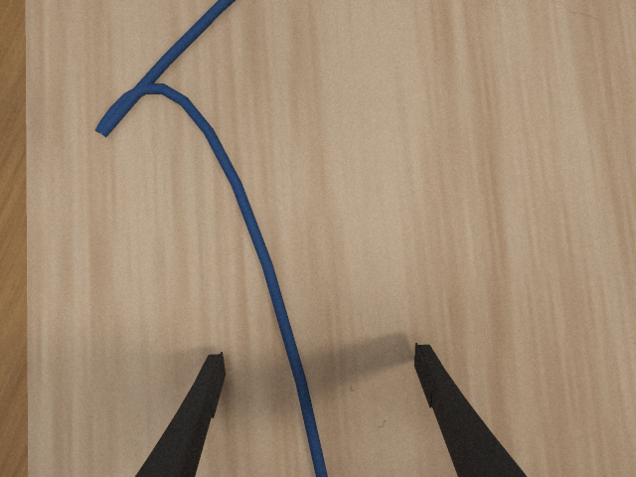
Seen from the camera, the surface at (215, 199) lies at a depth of 15.8 cm.
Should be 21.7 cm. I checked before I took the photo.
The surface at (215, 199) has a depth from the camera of 21.7 cm.
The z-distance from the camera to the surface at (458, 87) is 23 cm.
